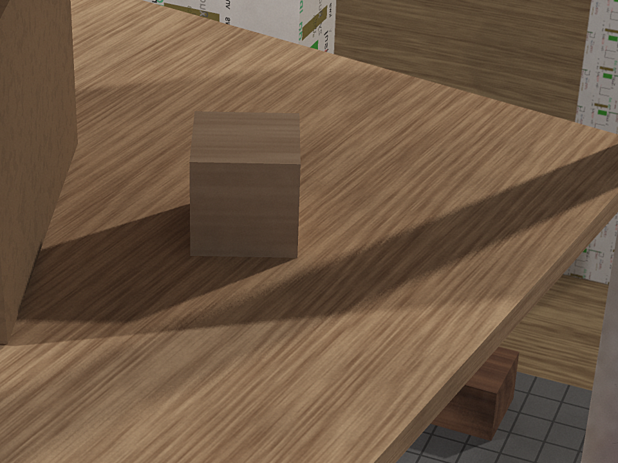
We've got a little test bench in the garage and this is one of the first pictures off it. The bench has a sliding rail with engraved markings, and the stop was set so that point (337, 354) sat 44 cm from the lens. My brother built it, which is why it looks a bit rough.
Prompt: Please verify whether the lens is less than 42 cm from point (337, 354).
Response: No.

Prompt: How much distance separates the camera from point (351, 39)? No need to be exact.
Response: 350 cm.

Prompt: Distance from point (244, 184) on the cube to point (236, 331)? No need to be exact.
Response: 5 cm.

